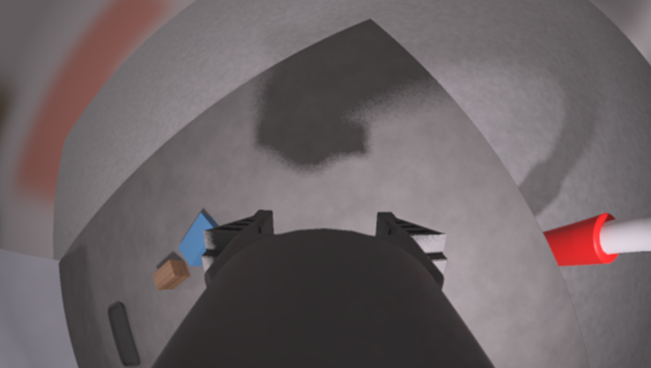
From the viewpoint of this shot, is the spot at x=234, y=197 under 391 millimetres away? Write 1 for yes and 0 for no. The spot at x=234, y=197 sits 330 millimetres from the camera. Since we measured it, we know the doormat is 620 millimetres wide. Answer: 1
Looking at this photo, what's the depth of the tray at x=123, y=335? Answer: 316 millimetres
